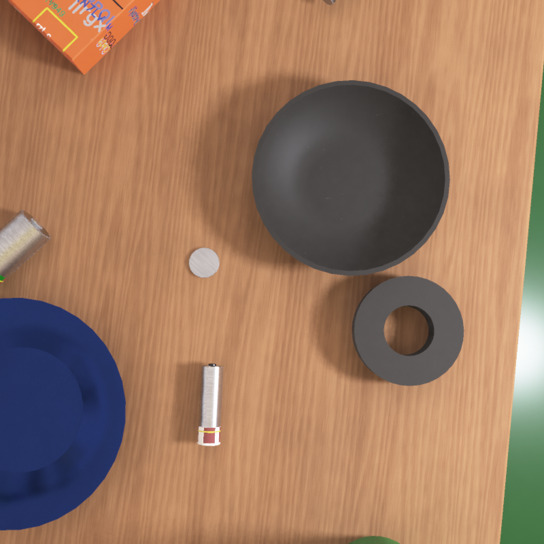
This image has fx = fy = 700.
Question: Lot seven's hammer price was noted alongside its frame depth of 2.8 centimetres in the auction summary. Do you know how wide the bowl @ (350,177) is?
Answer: 12.5 centimetres.

